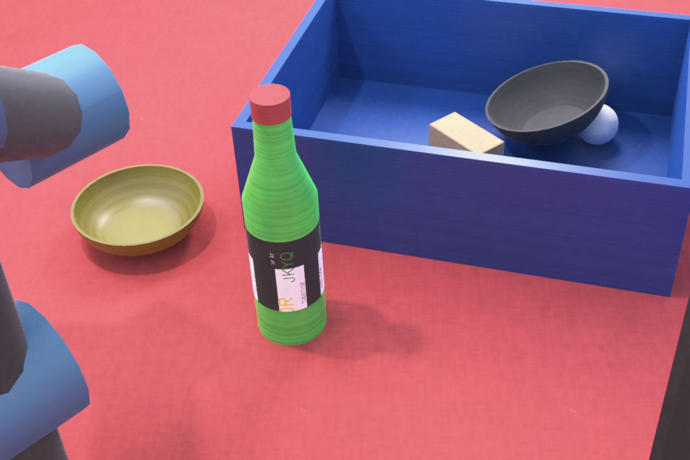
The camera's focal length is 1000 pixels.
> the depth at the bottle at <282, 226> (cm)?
77.2 centimetres
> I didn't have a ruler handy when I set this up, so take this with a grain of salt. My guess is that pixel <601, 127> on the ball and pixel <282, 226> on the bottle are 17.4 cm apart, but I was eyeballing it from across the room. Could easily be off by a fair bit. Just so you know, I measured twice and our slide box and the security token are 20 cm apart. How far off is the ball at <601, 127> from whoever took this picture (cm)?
103.1 centimetres
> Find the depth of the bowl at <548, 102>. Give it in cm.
107.2 centimetres
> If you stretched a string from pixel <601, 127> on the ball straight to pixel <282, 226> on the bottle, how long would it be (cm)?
41.9 centimetres
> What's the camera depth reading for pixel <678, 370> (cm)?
56.1 centimetres
